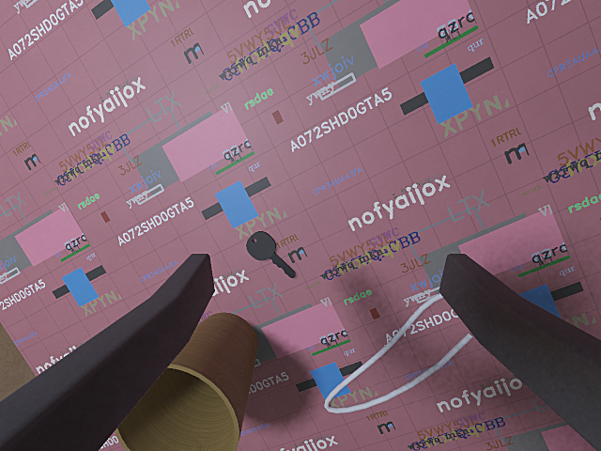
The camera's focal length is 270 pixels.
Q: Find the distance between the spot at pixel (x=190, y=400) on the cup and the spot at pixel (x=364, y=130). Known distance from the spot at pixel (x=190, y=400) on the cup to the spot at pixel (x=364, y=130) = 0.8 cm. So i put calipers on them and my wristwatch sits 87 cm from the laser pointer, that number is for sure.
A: About 27 cm, going by the photo. Is 0.8 cm a typo?
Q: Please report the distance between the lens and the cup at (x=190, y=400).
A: Depth: 23 cm.
